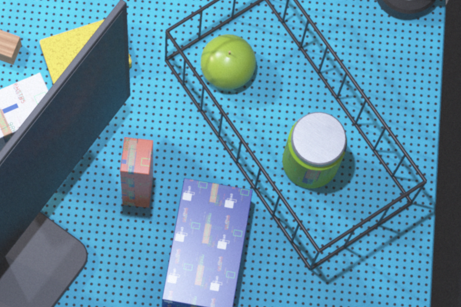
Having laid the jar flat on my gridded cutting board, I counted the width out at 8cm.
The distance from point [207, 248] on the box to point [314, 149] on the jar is 21cm.
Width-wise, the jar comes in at 8cm.
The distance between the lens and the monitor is 211cm.
